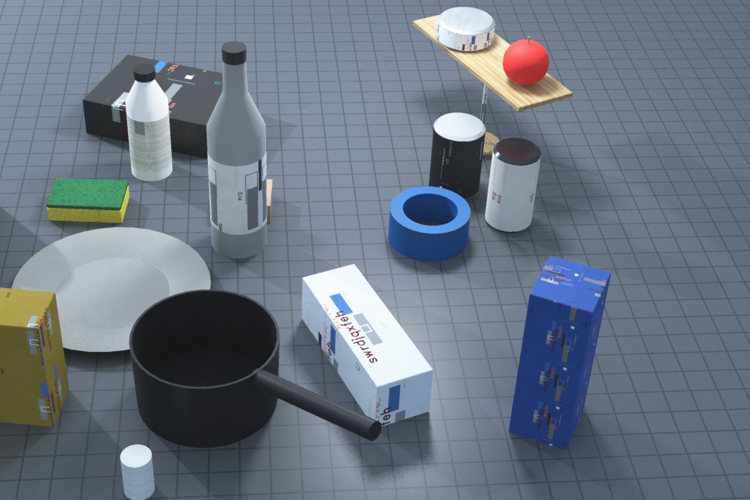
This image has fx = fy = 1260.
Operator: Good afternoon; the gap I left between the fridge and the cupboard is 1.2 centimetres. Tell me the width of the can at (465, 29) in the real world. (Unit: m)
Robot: 0.08 meters
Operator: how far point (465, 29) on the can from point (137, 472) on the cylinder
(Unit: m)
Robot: 0.85 meters
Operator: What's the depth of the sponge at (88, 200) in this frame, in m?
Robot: 1.74 meters
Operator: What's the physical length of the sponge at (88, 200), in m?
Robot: 0.11 meters
